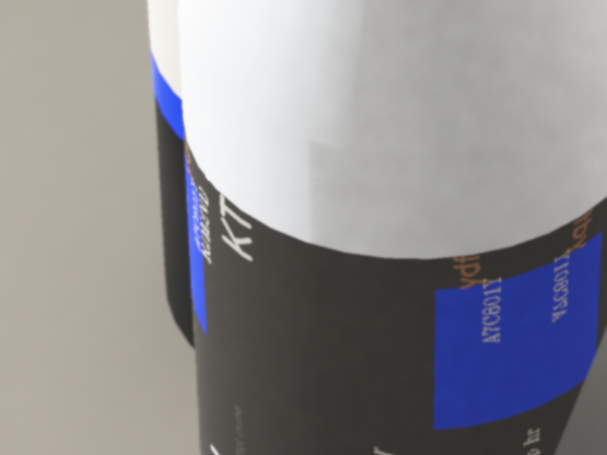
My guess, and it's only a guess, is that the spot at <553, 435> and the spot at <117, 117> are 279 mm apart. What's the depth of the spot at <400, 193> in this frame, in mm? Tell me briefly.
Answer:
Approximately 397 mm.
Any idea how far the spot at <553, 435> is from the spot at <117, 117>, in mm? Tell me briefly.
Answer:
Looks like 161 mm.
